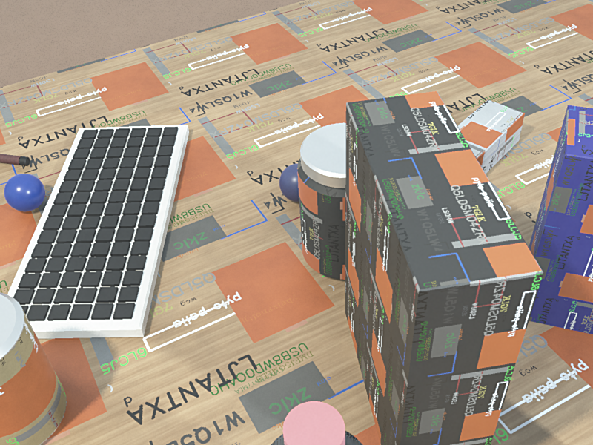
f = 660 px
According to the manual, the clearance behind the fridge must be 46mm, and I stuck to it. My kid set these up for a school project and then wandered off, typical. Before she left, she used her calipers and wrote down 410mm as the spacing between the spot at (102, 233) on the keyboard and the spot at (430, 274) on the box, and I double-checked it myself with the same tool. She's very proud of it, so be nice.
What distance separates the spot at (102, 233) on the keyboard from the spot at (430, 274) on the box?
410mm
